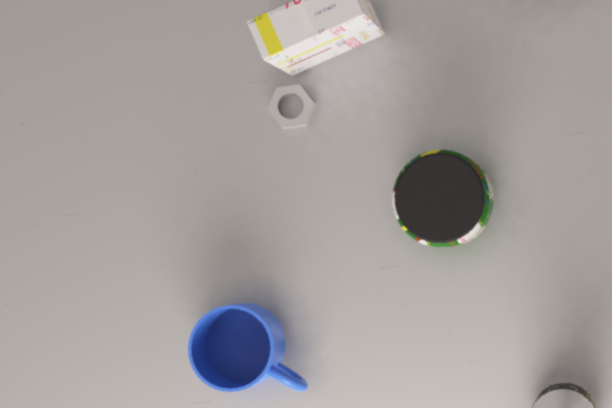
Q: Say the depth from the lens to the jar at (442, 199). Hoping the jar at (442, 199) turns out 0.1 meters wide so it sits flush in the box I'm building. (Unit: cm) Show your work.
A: Actual span ≈ 9.0 cm
Edge pixels: (392, 198), (492, 198)
Apparent span = 492 − 392 = 100 px
Focal length ≈ 2220 px
Depth = focal length × actual span ÷ apparent span = 2220 × 9.0 ÷ 100 = 199.8 cm
